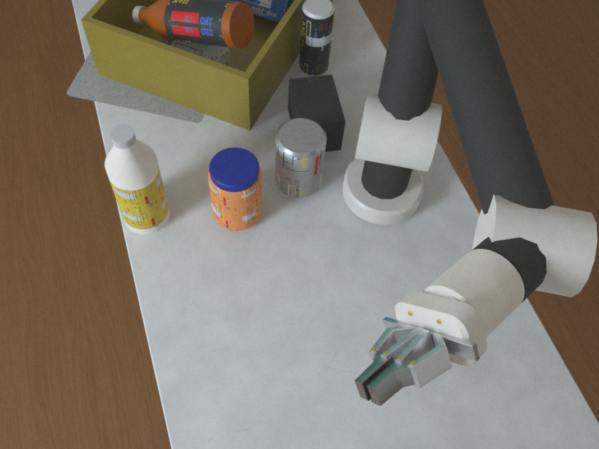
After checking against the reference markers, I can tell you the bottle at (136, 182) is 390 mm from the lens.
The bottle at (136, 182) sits 390 mm from the camera.
